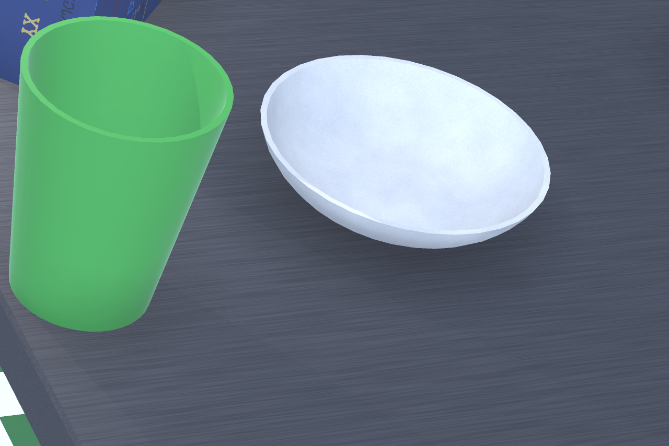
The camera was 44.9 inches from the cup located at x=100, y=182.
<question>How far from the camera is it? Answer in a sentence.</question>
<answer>The cup located at x=100, y=182 sits 44.9 inches from the camera.</answer>
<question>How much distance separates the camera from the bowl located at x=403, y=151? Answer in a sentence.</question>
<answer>Measured from the camera, the bowl located at x=403, y=151 is 53.7 inches away.</answer>
